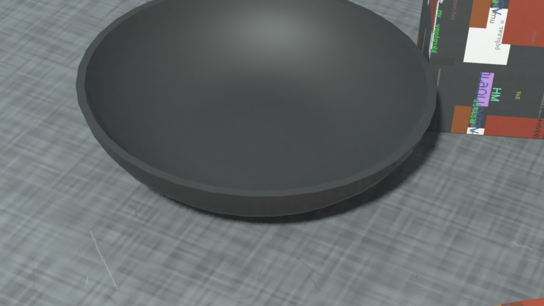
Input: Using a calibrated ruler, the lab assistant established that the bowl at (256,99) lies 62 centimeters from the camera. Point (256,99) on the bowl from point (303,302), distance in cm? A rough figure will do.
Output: Straight line: 14 centimeters.
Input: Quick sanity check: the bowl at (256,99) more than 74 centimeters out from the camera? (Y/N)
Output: N
